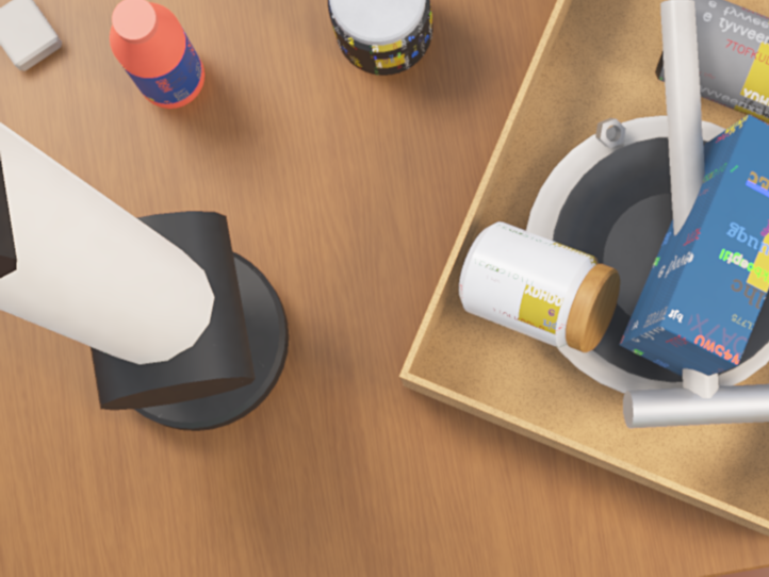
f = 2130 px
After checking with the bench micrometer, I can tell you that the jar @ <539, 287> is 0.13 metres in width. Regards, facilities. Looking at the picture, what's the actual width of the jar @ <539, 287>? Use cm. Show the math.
Physical size = 13.0 cm (as stated)
No estimate is needed, so the answer is 13.0 cm.
